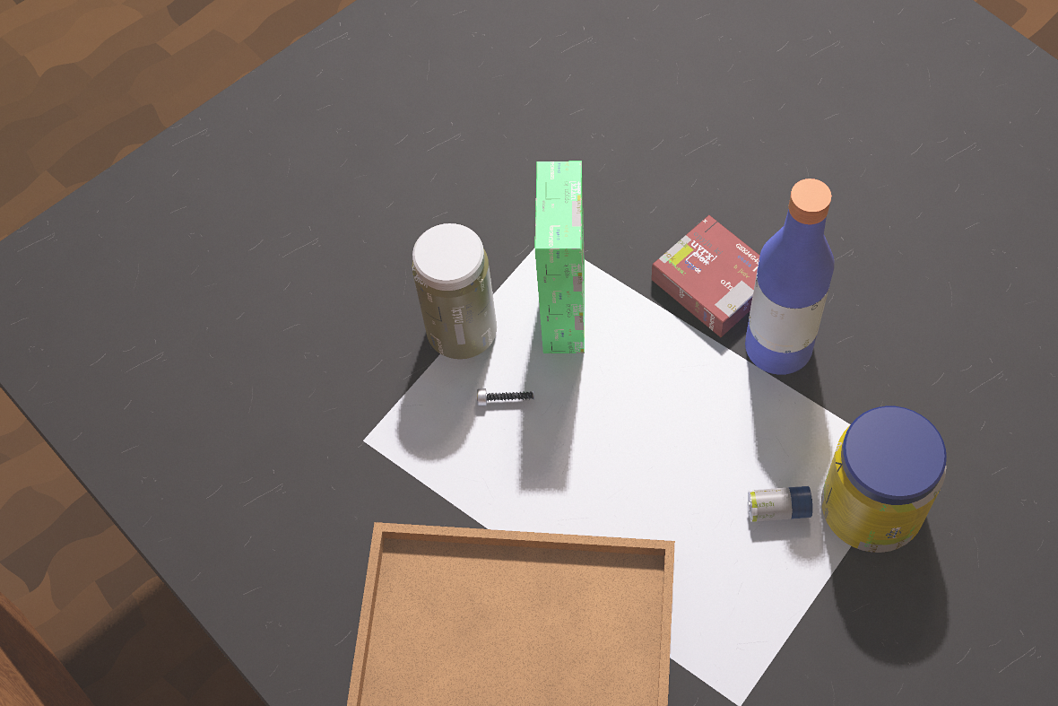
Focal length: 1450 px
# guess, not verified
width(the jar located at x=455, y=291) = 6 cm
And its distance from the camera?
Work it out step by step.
Physical span ≈ 6.1 cm
Endpoints: (418, 299), (490, 283)
Apparent span = √((490 − 418)² + (299 − 283)²) = 74 px
Distance from the camera = focal length × physical span / apparent span = 1450 × 6.1 / 74 = 119.5 cm
